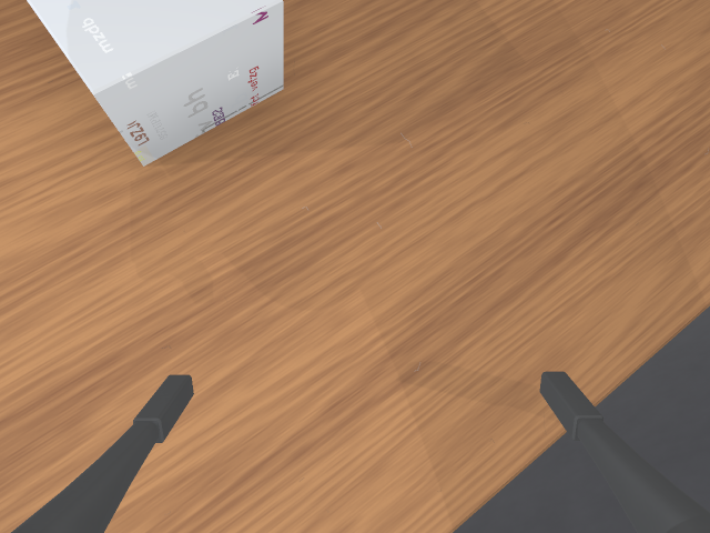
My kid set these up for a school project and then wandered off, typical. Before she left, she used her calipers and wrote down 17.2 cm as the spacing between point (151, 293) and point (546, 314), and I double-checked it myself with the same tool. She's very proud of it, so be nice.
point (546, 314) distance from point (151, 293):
17.2 cm
